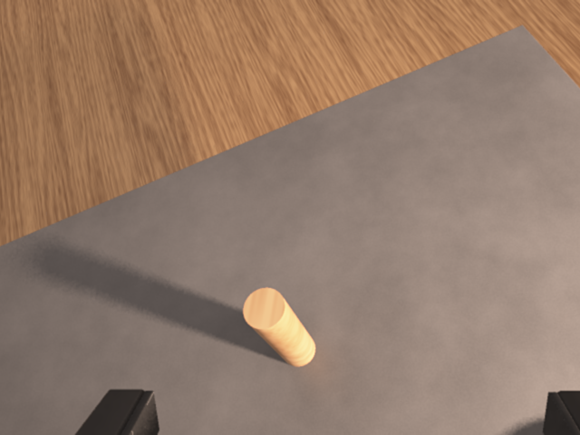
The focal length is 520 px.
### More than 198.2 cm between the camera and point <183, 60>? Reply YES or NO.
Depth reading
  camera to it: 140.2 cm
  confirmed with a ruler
NO

